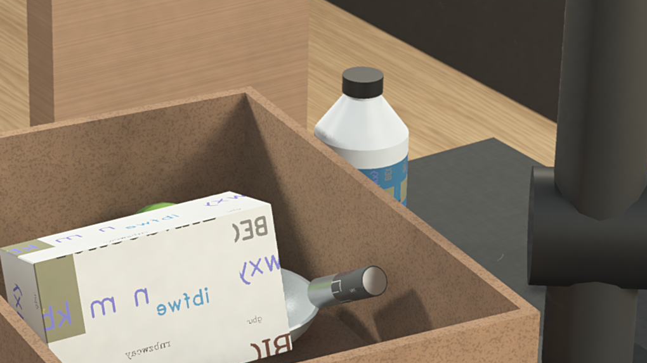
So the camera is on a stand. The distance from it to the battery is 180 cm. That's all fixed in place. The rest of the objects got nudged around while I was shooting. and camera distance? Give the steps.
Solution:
Distance from the camera = 180.0 cm (from the question)
So the depth is 180.0 cm.
